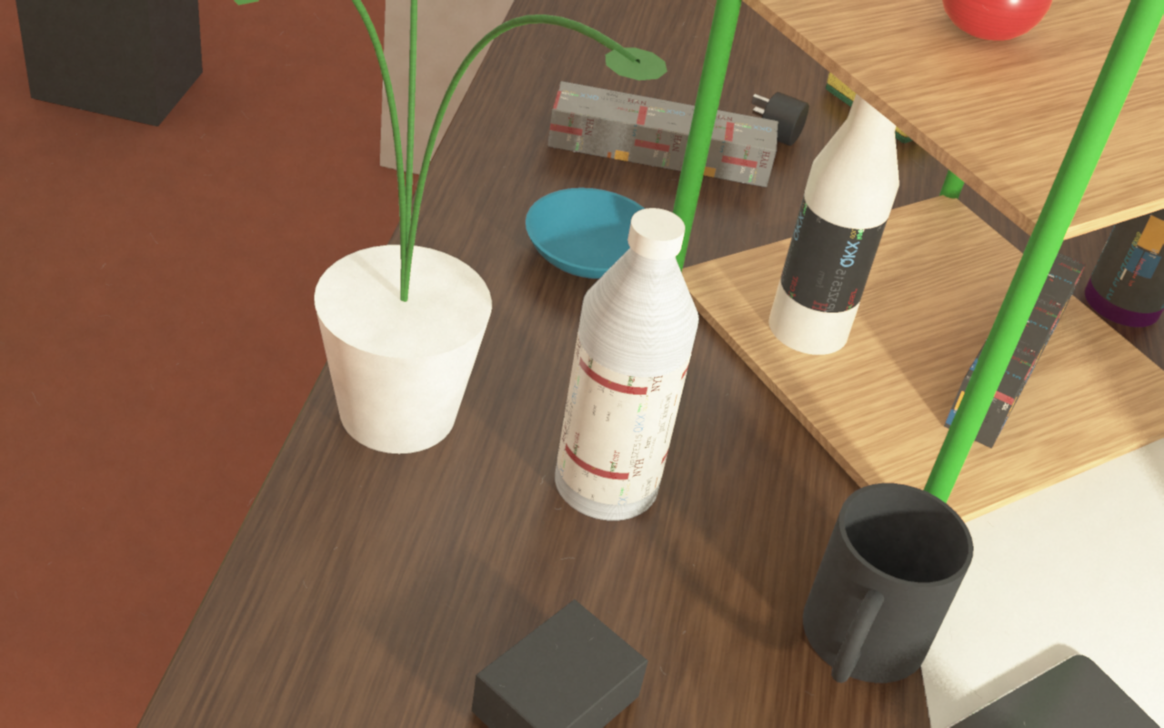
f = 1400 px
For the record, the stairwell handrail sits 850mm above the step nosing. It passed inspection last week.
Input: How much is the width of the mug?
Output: Approximately 75mm.
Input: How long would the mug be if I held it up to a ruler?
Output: 116mm, roughly.
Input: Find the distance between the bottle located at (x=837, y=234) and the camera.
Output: Roughly 953mm.
